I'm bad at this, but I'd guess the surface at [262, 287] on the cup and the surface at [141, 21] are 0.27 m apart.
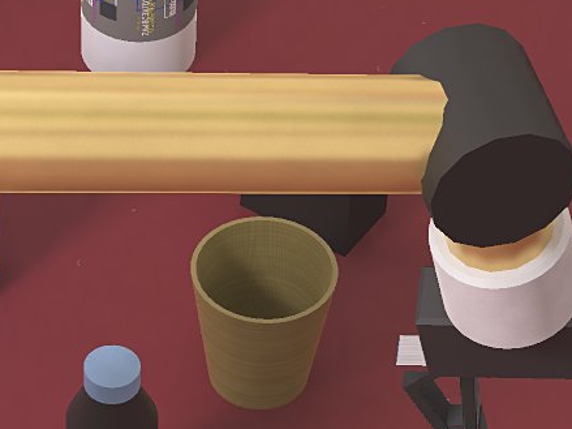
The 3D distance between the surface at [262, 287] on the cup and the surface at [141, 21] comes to 0.23 m.
